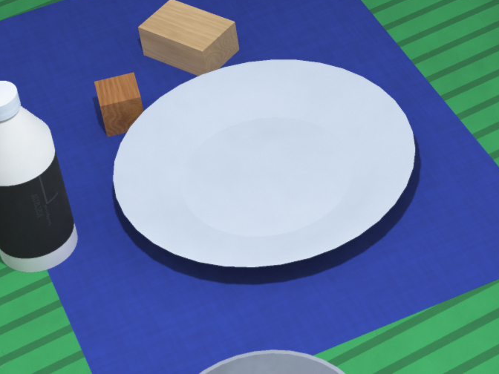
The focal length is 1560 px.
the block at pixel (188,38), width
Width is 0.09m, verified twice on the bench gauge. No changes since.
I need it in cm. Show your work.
Actual size ≈ 9.0 cm (your figure)
So the width is 9.0 cm.
